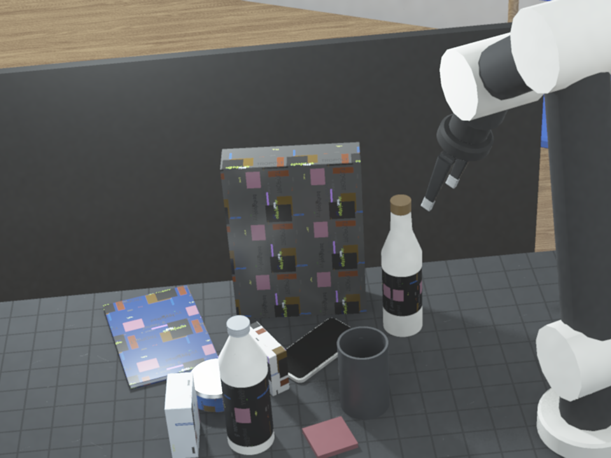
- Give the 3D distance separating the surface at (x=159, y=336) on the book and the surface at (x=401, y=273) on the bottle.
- 0.39 metres
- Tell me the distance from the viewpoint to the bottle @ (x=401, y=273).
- 1.88 metres
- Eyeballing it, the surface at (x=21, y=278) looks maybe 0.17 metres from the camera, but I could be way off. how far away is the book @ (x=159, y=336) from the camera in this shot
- 1.97 metres
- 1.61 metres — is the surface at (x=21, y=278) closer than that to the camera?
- No
